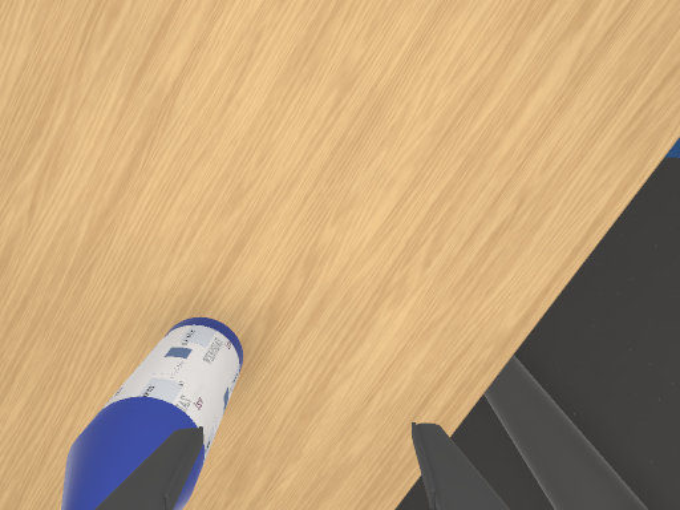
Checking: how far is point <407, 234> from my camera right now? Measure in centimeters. 31.8cm
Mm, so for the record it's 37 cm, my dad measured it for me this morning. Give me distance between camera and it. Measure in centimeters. 37cm
